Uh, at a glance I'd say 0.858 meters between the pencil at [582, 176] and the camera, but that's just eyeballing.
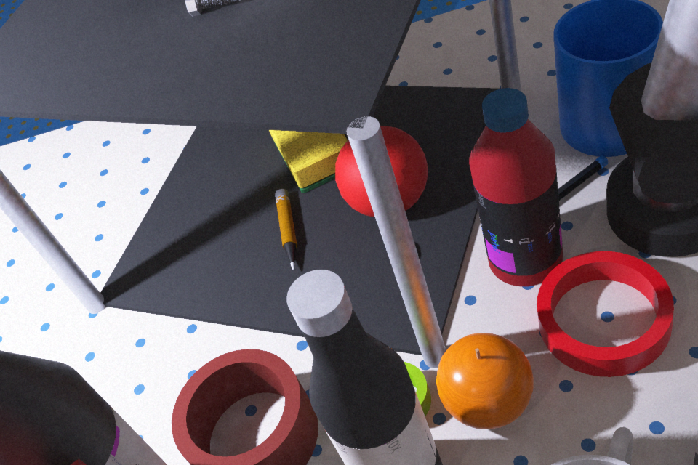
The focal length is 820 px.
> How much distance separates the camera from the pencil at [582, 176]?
Around 0.711 meters.
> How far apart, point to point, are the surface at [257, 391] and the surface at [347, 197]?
0.181 meters
